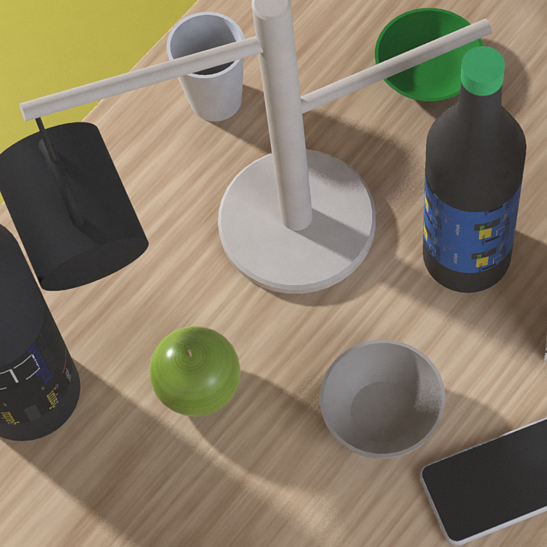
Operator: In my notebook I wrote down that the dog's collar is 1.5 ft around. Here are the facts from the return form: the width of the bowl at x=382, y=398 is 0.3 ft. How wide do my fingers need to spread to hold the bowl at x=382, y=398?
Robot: No need to estimate: it's 0.3 ft.
